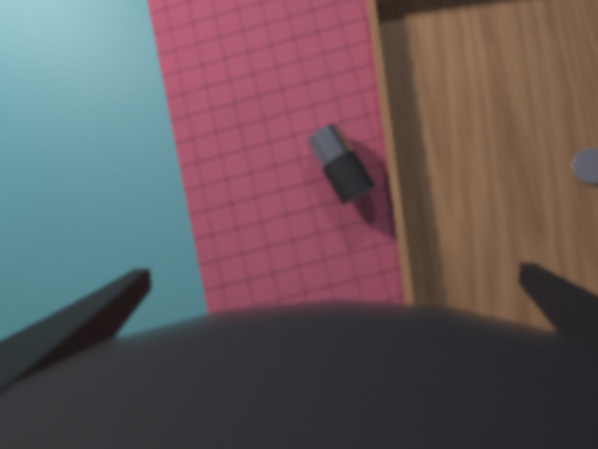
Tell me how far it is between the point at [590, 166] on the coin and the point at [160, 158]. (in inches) 11.8 in
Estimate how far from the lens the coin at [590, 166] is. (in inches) 11.2 in
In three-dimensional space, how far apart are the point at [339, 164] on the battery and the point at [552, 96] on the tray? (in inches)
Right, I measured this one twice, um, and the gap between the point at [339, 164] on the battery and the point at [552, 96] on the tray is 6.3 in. 6.3 in
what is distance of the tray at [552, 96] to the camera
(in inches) 12.1 in
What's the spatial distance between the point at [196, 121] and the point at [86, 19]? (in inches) 5.3 in
